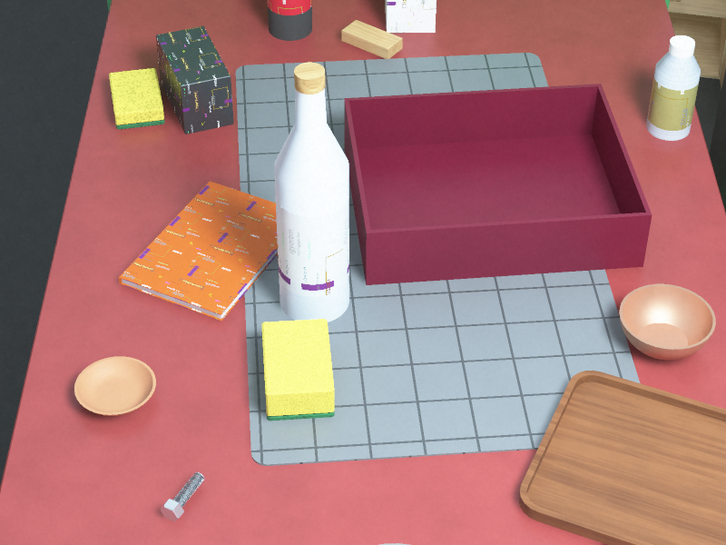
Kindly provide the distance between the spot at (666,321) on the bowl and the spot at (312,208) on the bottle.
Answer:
1.3 feet.
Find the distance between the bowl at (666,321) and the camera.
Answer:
5.4 feet.
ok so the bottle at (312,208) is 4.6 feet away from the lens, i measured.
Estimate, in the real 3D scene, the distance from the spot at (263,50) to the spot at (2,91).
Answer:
3.8 feet.
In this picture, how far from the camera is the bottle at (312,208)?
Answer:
4.6 feet.
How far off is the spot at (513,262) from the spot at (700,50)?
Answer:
5.2 feet.
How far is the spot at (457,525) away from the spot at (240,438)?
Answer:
0.7 feet.
